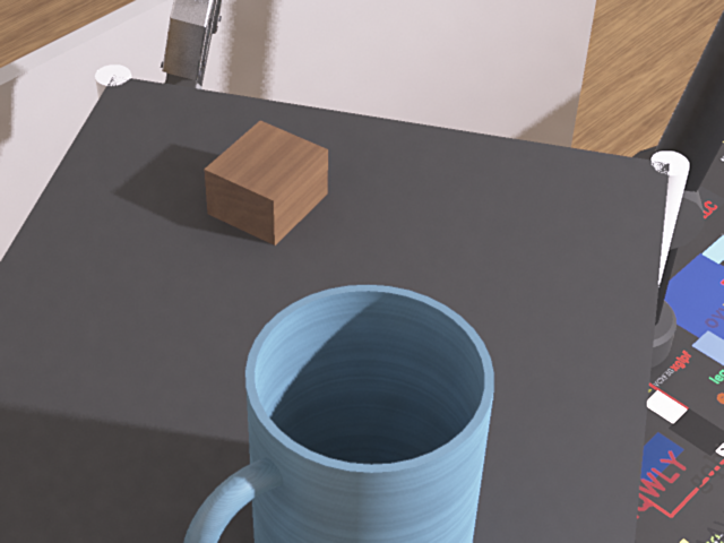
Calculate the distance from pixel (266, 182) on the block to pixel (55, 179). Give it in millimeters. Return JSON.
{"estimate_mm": 112}
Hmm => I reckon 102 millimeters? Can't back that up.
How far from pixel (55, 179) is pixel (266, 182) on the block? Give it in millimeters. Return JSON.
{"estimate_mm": 112}
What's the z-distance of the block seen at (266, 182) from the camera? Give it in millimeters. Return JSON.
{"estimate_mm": 613}
